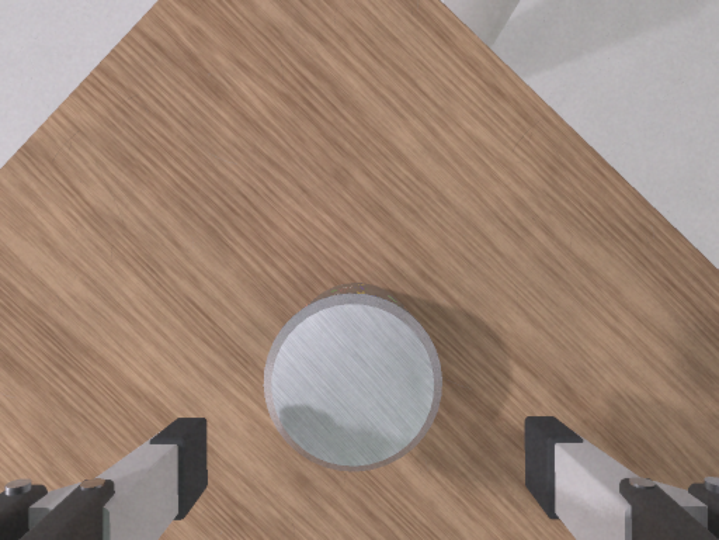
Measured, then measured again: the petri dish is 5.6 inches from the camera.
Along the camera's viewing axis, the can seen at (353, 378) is 8 inches out.
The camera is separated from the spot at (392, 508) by 12.4 inches.
